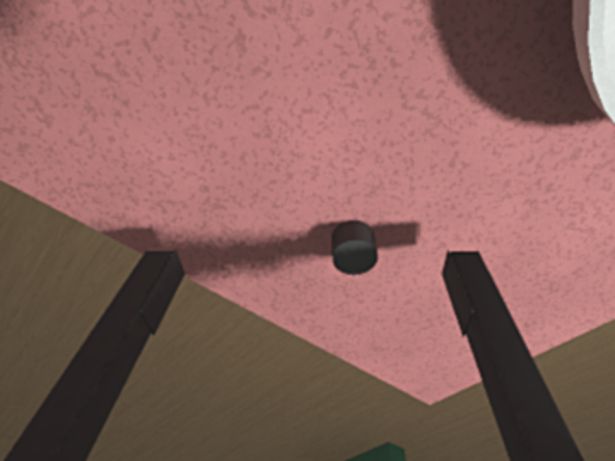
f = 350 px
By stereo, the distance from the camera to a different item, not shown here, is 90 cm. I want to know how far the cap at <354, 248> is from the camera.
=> 13.5 cm
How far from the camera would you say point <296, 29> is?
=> 10.5 cm
